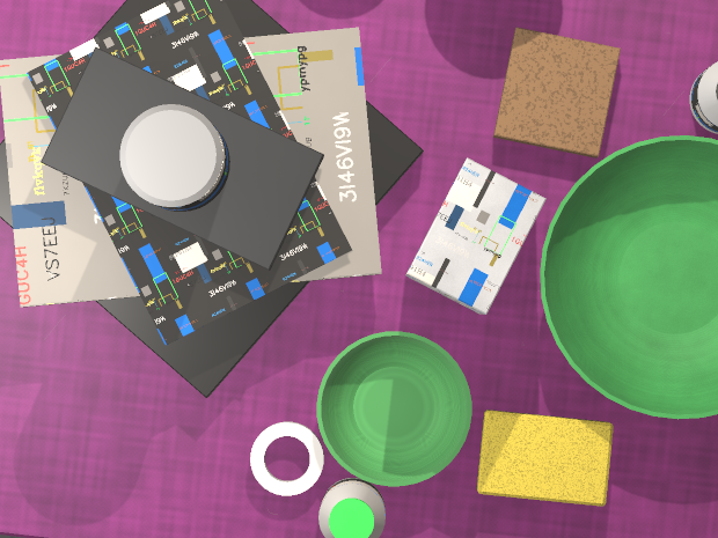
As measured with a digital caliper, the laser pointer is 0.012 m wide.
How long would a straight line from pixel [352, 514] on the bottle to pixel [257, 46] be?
0.33 m

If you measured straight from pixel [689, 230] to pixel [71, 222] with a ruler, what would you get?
0.43 m

